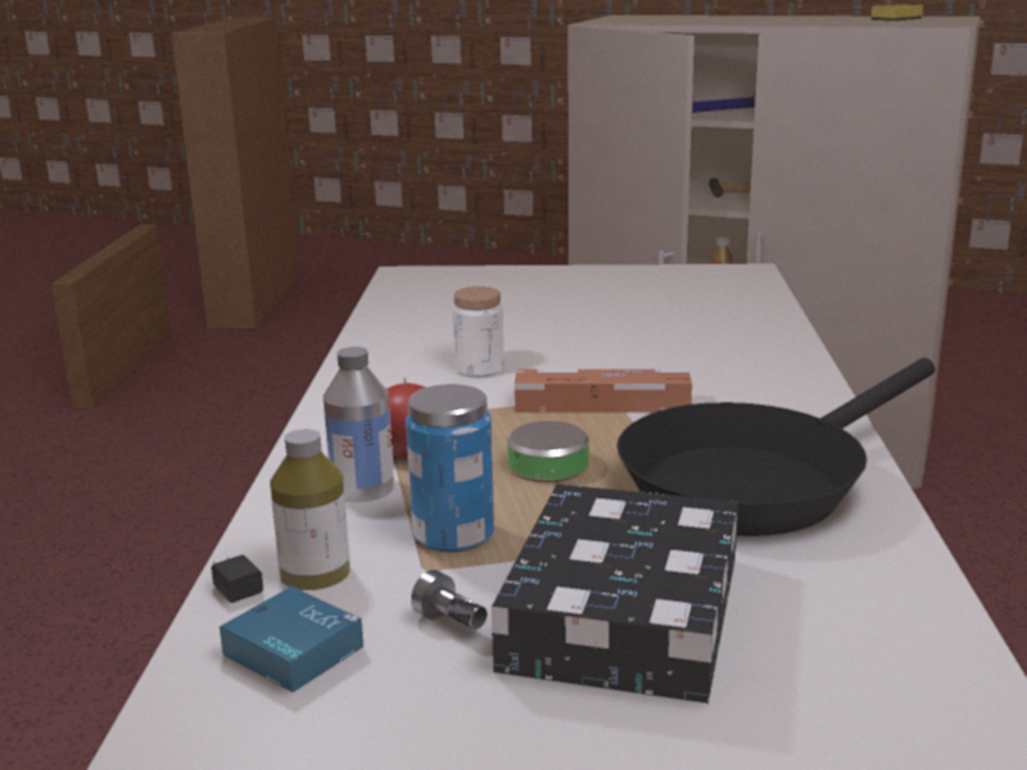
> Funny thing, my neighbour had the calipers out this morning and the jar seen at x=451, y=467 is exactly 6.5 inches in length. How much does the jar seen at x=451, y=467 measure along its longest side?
6.5 inches
